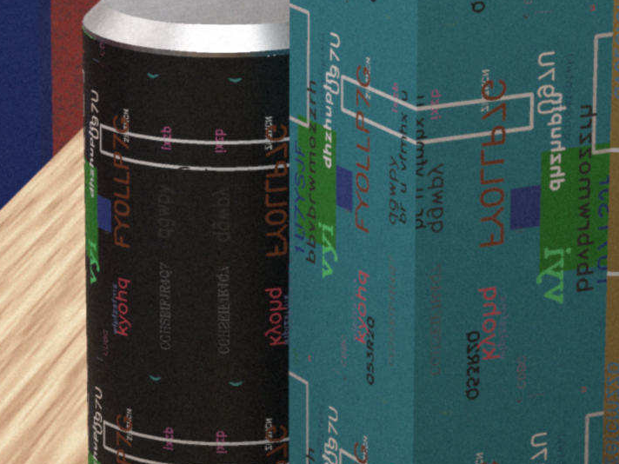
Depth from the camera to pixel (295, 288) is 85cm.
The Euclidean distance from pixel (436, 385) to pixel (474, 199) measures 3.9cm.
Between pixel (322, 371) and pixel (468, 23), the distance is 9.1cm.
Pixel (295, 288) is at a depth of 85cm.
